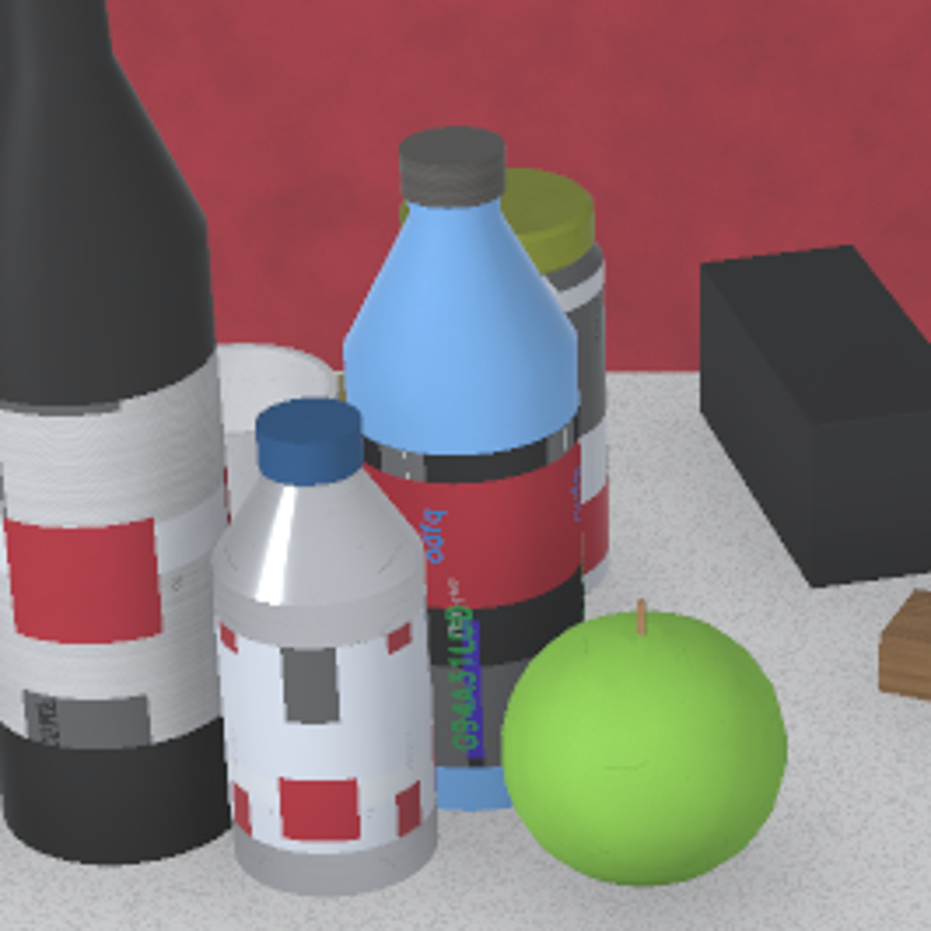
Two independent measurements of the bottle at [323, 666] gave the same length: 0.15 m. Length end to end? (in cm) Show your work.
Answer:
Real size: about 15.0 cm (your figure)
Answer: 15.0 cm
